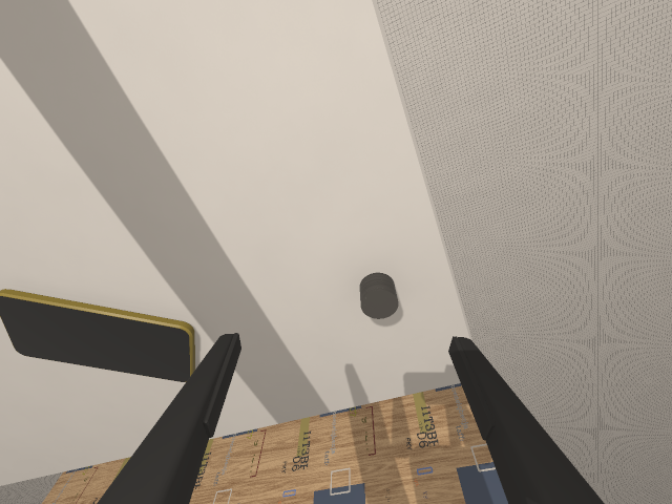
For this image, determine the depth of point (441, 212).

around 871 mm

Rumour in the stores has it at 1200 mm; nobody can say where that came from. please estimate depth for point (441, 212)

around 871 mm

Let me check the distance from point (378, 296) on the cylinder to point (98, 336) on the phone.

around 244 mm

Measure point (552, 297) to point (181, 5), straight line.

around 1188 mm

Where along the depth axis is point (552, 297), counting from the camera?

around 1014 mm

